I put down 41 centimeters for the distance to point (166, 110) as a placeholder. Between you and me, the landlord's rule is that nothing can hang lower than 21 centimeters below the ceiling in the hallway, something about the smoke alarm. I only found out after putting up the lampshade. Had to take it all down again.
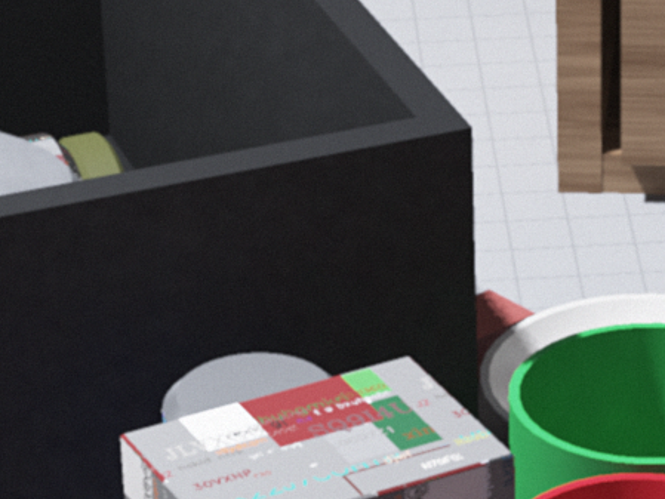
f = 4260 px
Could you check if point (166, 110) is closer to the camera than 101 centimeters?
no
